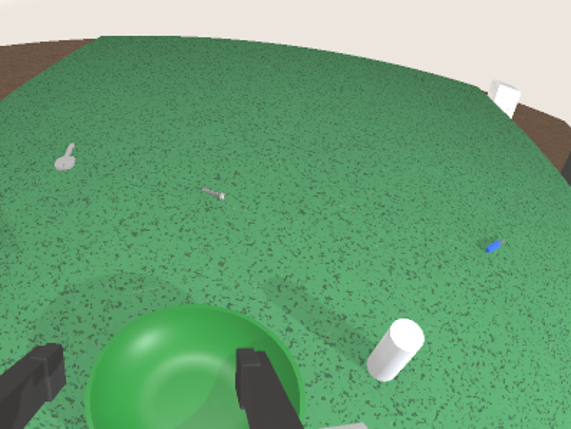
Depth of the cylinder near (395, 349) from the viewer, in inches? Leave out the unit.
8.3
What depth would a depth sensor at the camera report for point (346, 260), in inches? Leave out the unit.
12.5
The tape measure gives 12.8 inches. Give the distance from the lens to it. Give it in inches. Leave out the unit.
12.8
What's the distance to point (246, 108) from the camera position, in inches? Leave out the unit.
21.1
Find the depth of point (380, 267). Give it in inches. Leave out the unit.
12.8
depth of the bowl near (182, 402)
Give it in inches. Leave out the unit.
7.9
